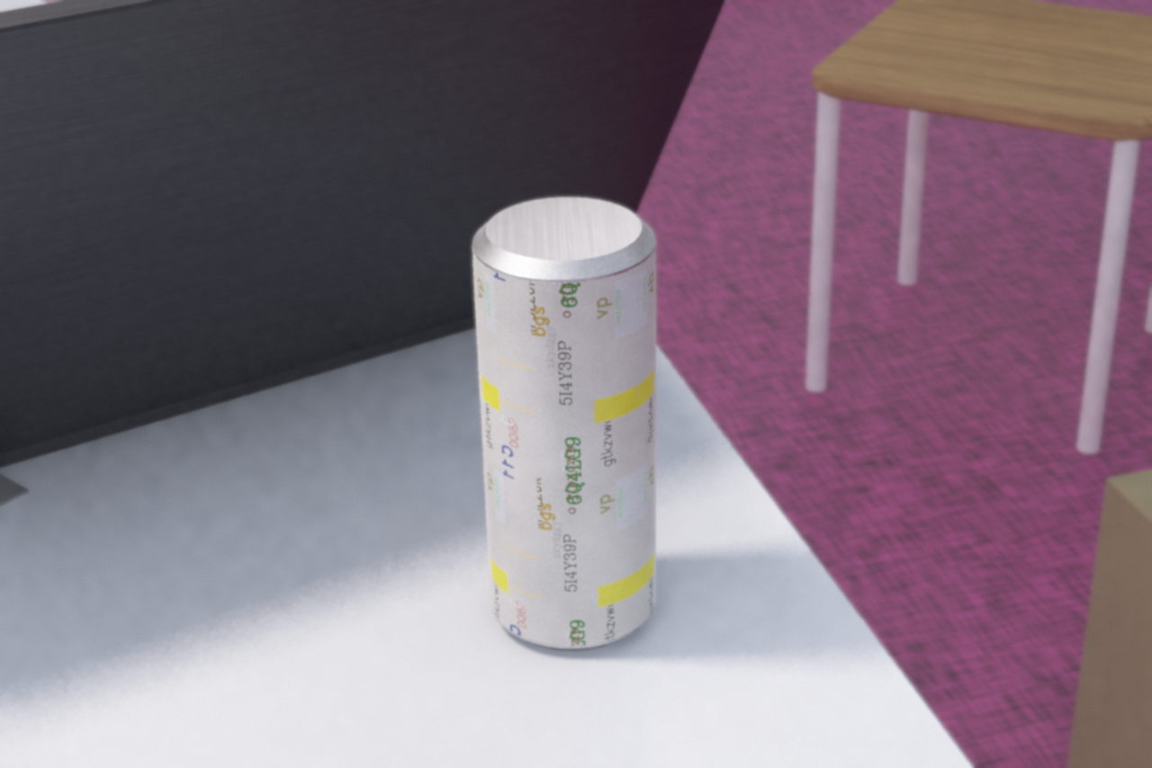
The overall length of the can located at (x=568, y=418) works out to 14 centimeters.
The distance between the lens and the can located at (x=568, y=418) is 54 centimeters.
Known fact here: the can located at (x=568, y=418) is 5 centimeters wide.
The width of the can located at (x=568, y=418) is 5 centimeters.
